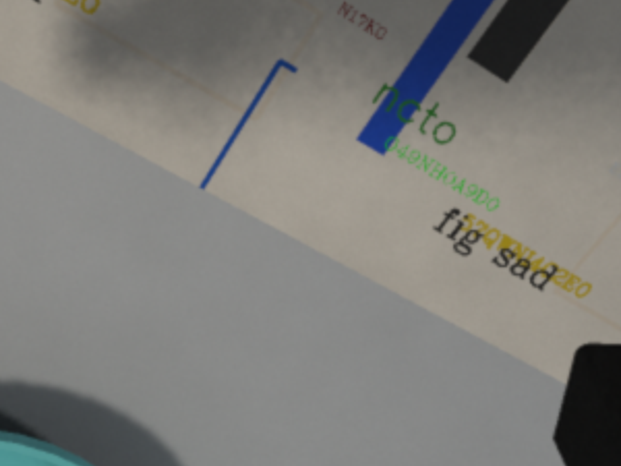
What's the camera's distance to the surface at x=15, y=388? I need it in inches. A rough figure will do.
Approximately 10in.
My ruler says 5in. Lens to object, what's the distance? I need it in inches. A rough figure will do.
That's 5in.
